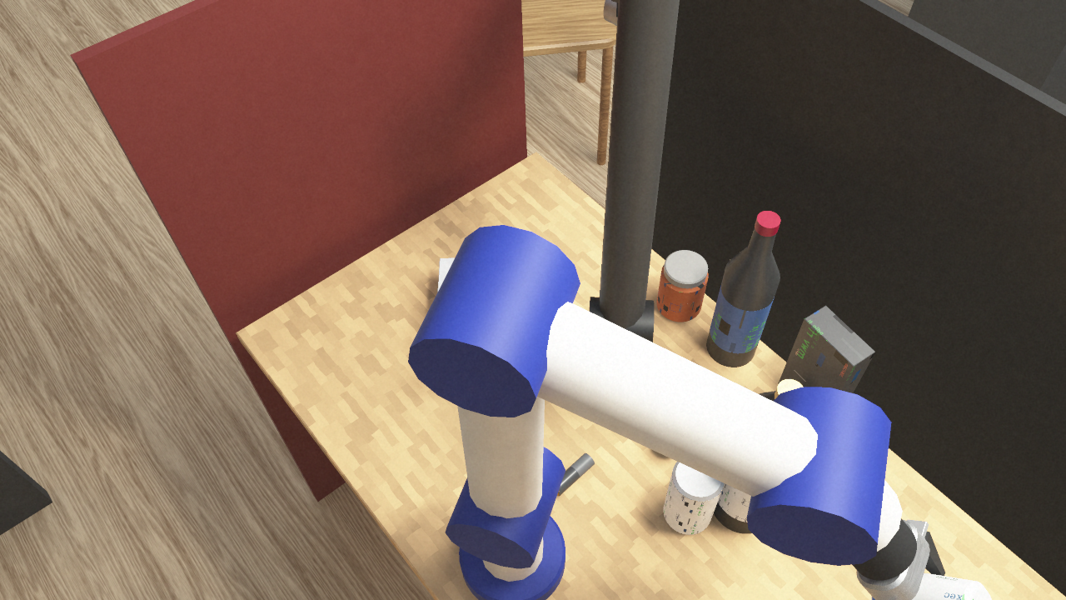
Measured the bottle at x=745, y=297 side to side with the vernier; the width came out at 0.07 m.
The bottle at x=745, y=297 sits 1.13 m from the camera.
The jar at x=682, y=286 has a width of 0.06 m.
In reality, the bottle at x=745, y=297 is 0.07 m wide.
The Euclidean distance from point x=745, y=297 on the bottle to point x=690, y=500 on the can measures 0.27 m.
